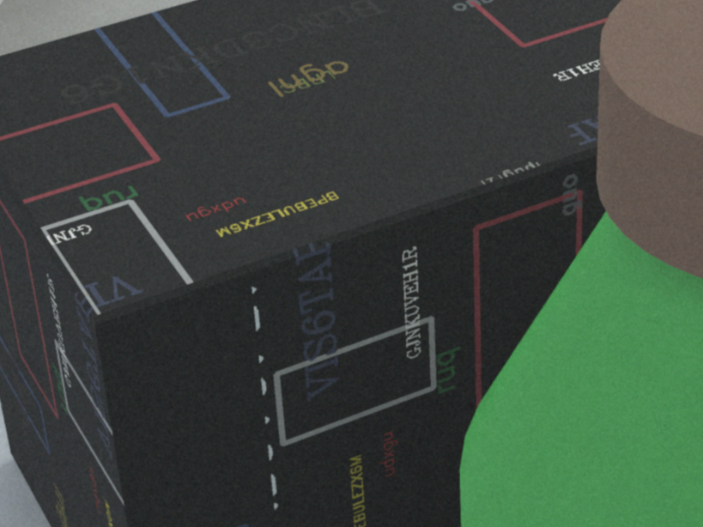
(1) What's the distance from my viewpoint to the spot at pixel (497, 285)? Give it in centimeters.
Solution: 28.1 cm.
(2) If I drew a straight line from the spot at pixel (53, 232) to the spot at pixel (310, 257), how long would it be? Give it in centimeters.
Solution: 3.5 cm.
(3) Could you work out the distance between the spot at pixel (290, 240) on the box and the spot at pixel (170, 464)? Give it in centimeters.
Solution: 3.5 cm.
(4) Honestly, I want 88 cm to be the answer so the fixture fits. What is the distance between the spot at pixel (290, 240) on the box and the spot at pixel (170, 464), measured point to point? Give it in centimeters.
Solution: 3.5 cm.
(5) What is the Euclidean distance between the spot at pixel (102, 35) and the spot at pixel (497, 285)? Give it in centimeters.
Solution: 7.4 cm.
